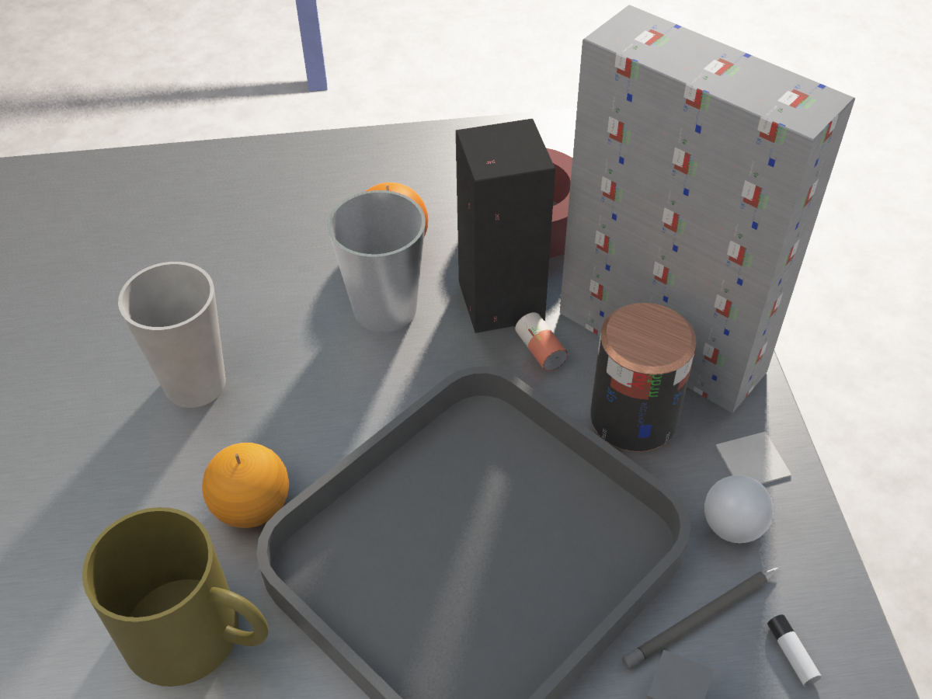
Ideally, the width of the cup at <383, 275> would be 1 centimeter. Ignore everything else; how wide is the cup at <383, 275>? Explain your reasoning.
Depth ≈ 90.9 cm
Edge pixels: (337, 256), (420, 265)
Size in the image = √((420 - 337)² + (265 - 256)²) = 83 px
Focal length ≈ 1060 px
Actual size = depth × size in the image / focal length = 90.9 × 83 / 1060 = 7.1 cm
